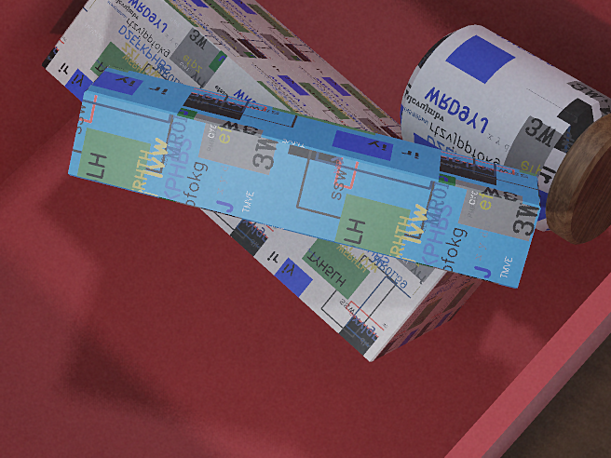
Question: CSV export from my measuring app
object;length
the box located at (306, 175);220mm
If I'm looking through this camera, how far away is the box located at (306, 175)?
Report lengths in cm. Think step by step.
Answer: True span ≈ 22.0 cm, as given
Opposite edges: (79, 117), (532, 233)
Apparent span = sqrt((532 - 79)^2 + (233 - 117)^2) = 468 px
Focal length ≈ 1680 px
Depth = focal length * true span / apparent span = 1680 * 22.0 / 468 = 79.0 cm
